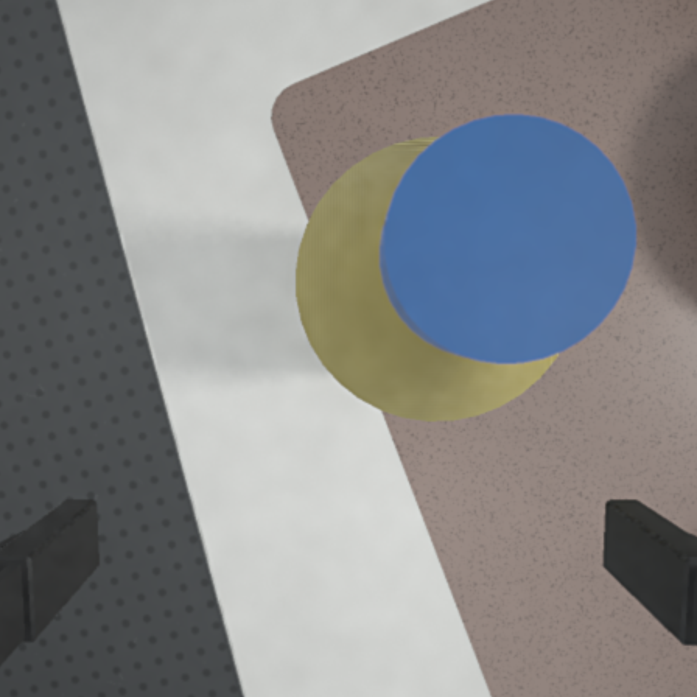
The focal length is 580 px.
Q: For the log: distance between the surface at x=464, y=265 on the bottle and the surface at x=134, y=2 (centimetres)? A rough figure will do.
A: 28 centimetres
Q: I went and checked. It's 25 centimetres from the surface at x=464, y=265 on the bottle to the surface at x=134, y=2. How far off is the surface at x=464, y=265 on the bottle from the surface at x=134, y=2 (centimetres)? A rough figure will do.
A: 25 centimetres
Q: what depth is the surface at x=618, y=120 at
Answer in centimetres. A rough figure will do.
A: 25 centimetres
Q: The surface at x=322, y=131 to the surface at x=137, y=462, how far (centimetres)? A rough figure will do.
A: 80 centimetres
